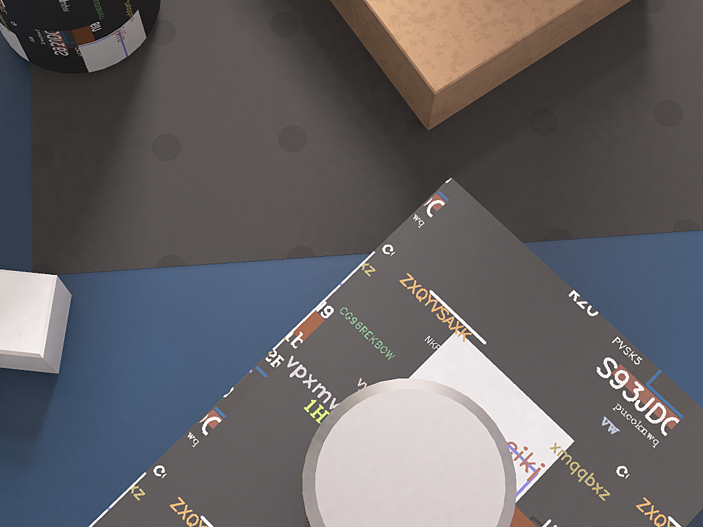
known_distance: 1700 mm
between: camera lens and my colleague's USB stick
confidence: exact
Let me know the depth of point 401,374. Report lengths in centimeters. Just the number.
53.4
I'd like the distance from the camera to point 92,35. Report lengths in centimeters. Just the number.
55.9
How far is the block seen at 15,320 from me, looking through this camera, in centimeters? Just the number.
52.9
